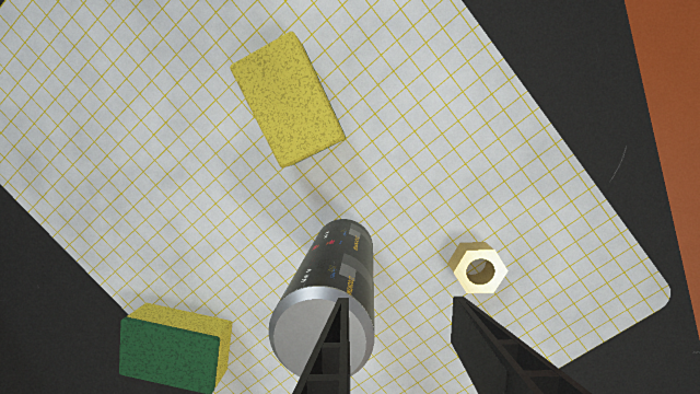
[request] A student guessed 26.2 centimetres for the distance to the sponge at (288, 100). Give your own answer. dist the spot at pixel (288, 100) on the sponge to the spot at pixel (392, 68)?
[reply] 9 centimetres.
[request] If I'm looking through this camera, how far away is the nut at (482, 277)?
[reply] 25.7 centimetres.
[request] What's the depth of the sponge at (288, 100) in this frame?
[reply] 22 centimetres.
